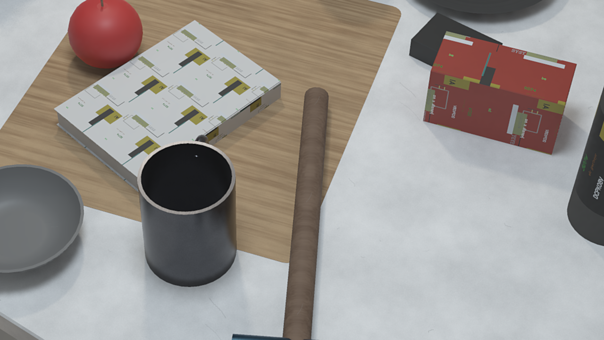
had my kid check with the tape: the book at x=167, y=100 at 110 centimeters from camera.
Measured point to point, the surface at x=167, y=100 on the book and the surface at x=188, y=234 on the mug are 19.8 centimeters apart.
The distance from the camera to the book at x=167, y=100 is 110 centimeters.
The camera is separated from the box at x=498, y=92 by 106.5 centimeters.
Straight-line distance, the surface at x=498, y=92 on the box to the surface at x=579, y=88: 13 centimeters.
